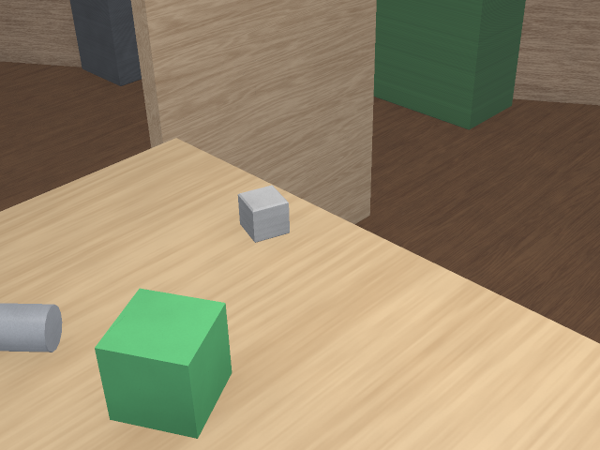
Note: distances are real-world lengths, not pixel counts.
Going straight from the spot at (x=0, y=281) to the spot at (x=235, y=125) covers 106.9 centimetres.
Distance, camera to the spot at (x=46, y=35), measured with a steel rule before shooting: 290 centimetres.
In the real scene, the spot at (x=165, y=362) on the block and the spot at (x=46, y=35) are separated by 277.6 centimetres, point to point.
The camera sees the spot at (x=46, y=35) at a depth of 290 centimetres.
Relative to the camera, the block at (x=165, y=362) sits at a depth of 37.3 centimetres.
